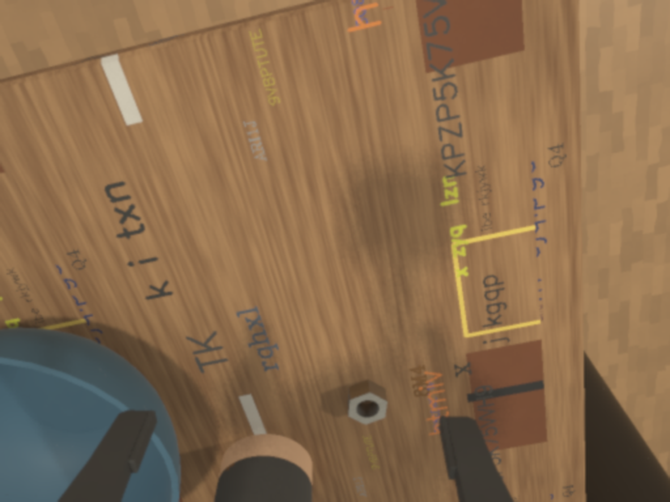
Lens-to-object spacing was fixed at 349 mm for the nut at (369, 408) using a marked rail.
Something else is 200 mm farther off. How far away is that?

That would be 549 mm.

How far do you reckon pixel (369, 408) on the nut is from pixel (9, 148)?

It comes to 250 mm.

